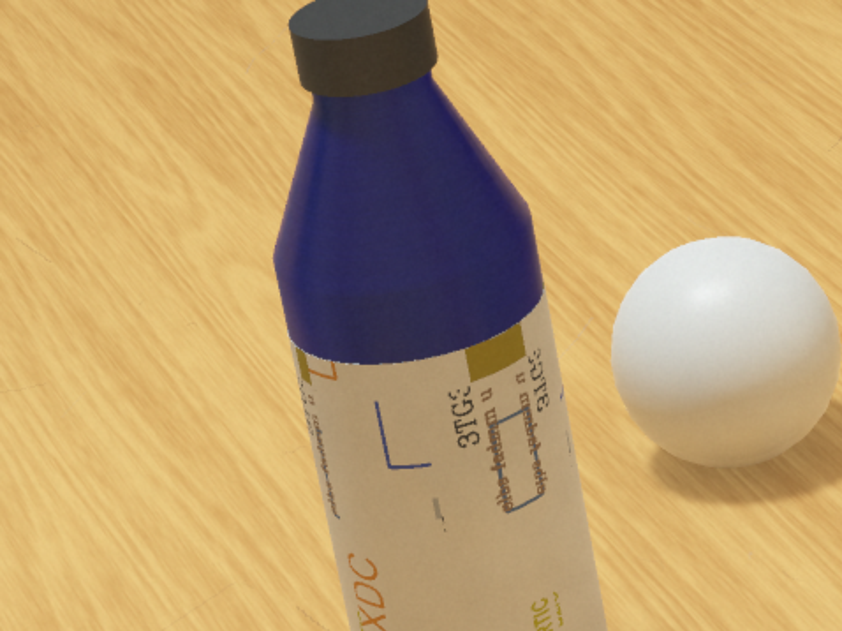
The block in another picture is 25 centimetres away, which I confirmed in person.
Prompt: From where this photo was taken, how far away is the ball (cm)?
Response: 109

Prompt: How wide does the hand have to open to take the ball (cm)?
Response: 5

